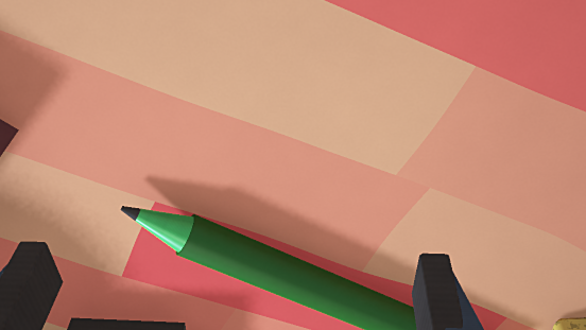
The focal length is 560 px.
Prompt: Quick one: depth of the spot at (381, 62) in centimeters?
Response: 14 cm

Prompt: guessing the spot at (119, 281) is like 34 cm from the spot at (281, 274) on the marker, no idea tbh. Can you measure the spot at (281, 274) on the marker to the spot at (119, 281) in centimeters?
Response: 6.3 cm

